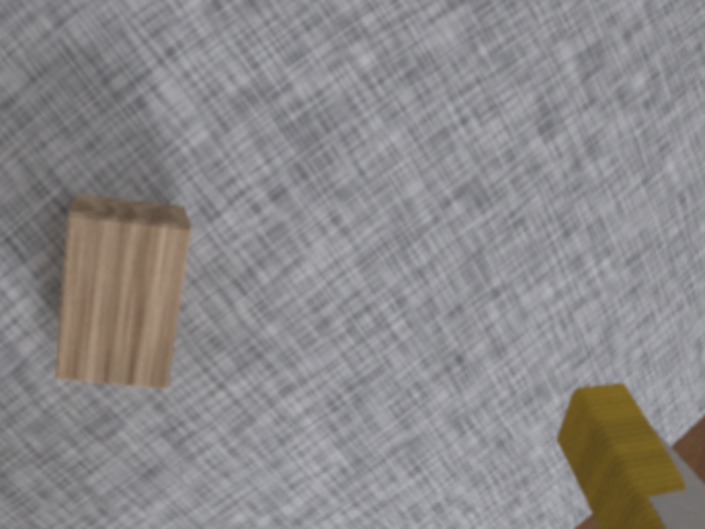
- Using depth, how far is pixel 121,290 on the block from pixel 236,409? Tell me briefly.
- Somewhere around 73 millimetres.
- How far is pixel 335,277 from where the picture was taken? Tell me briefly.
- About 225 millimetres.
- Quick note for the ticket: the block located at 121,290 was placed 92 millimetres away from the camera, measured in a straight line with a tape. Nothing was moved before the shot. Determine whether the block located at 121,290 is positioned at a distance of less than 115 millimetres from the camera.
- Yes
